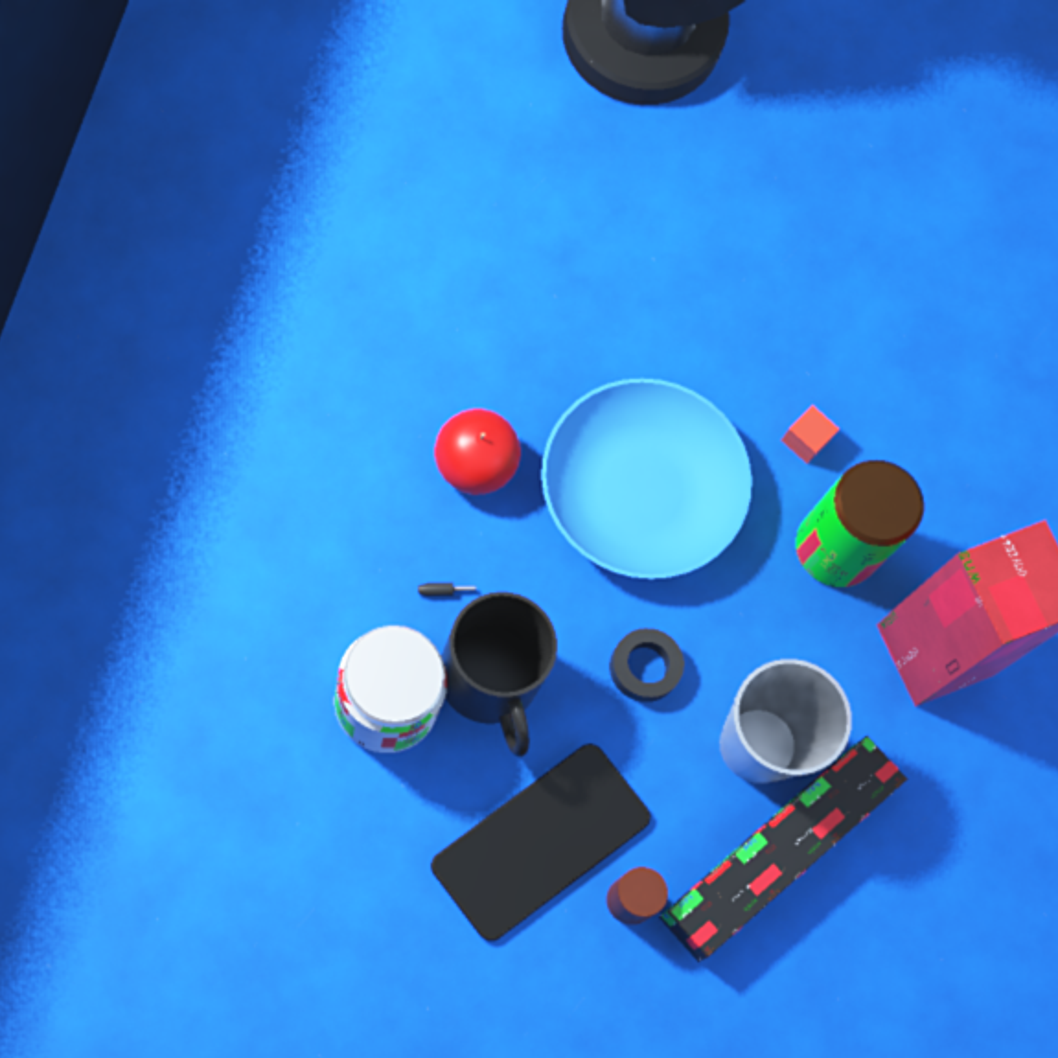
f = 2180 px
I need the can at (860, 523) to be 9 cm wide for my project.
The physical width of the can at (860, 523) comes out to 6 cm.
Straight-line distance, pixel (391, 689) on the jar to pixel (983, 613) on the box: 41 cm.
